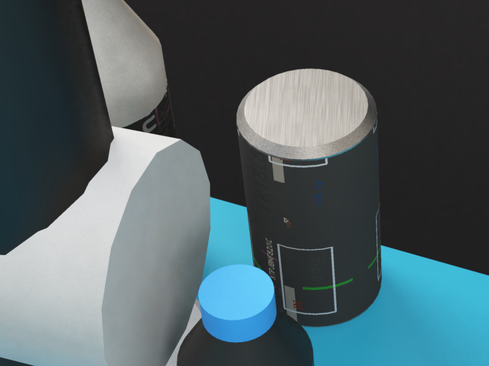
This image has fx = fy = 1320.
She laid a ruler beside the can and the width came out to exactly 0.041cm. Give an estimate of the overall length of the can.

Roughly 13.2cm at its longest.

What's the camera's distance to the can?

Depth: 60.8cm.

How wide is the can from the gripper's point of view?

I think there's been a mix-up: it looks like 6.4cm, not 0.041cm.

